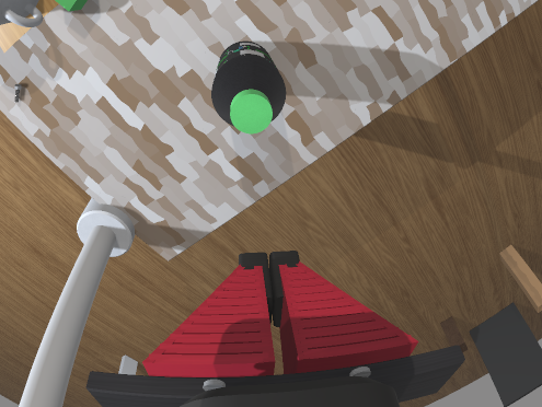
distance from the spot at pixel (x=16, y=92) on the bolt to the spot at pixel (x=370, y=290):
189.8 cm
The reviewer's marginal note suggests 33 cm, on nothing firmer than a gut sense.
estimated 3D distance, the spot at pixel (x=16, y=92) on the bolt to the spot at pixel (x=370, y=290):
189.8 cm
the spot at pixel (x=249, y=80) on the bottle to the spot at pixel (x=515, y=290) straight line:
280 cm
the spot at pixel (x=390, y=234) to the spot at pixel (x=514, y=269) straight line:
92.3 cm
